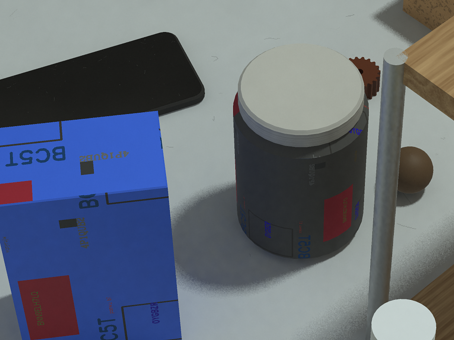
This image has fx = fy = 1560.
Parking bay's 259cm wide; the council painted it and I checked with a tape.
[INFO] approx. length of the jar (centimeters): 14
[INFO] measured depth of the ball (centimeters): 105
